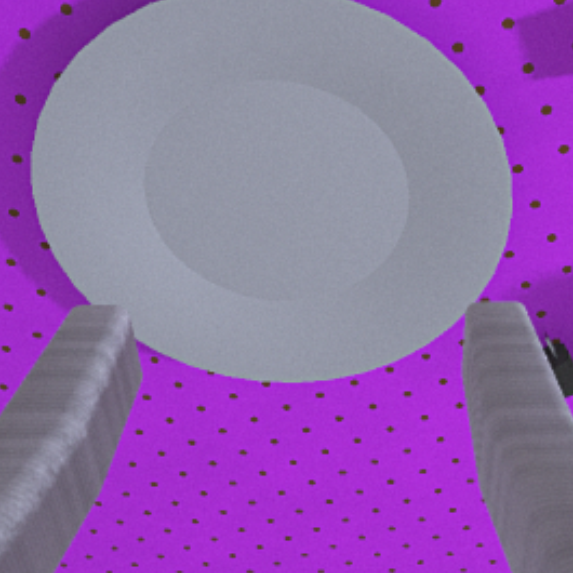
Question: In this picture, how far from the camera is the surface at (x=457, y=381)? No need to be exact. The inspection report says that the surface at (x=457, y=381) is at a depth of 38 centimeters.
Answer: Based on your figure, 38 centimeters.

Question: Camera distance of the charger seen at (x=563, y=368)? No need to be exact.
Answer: 35 centimeters.

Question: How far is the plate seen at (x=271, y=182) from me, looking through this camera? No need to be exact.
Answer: It's 31 centimeters away.

